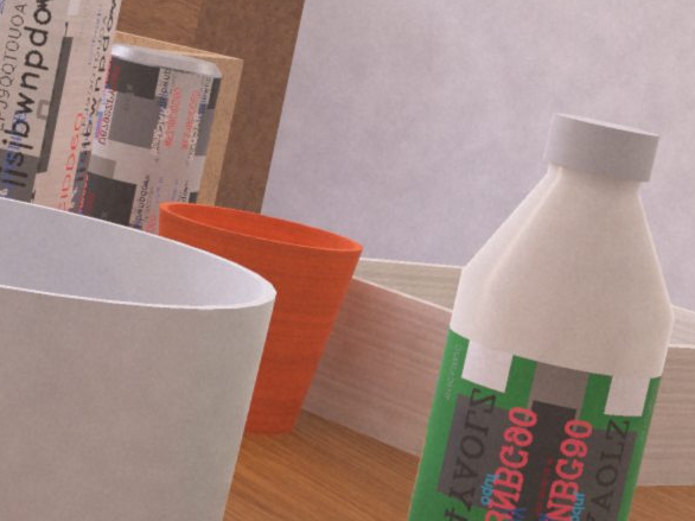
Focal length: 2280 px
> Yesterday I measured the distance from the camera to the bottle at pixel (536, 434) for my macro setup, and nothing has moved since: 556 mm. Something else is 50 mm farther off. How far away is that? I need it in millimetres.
That comes to 606 mm.
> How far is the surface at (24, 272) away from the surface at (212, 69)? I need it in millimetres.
The surface at (24, 272) and the surface at (212, 69) are 275 mm apart.
